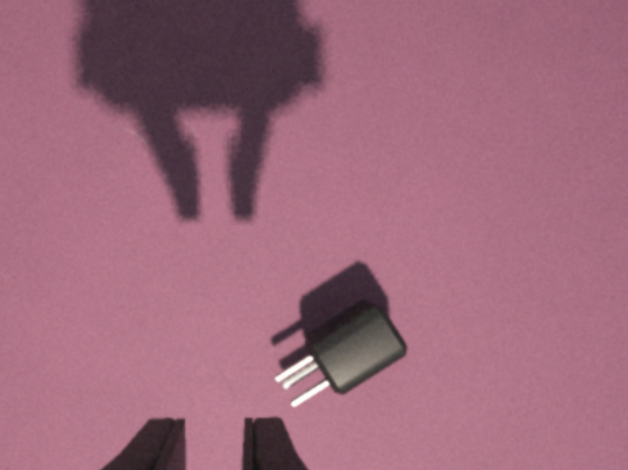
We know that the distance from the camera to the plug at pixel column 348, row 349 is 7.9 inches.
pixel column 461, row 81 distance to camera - 9.5 inches.
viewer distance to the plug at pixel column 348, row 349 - 7.9 inches.
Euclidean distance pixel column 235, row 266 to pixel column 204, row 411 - 2.4 inches.
